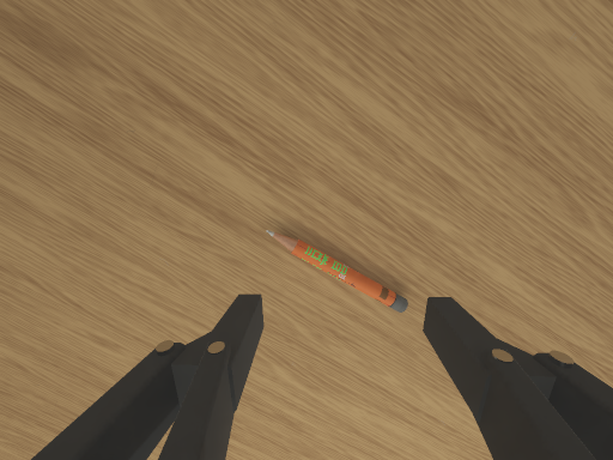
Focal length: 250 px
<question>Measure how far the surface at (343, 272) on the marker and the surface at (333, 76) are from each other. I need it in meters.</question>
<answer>0.146 metres</answer>
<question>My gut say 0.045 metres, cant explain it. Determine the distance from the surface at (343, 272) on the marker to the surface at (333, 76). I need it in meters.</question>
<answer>0.146 metres</answer>
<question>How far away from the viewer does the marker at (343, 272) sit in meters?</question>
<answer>0.203 metres</answer>
